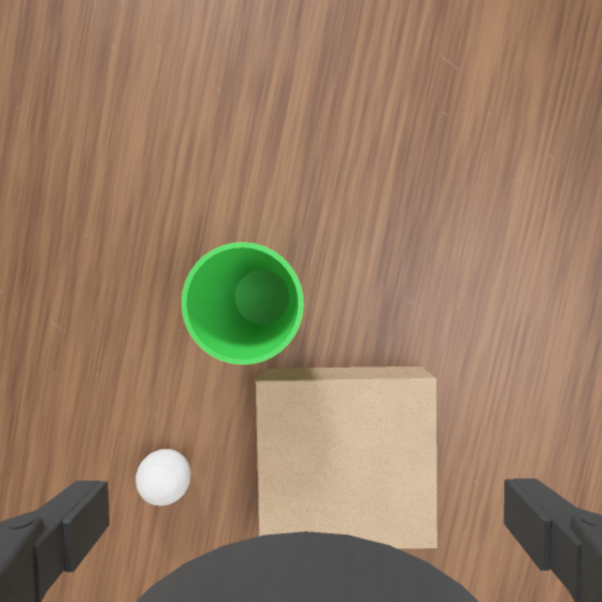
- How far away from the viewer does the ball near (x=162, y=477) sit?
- 34.8 cm
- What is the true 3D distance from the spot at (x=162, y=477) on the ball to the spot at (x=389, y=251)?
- 25.5 cm
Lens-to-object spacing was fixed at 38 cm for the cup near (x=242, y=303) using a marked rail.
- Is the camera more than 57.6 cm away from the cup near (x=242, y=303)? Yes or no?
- no
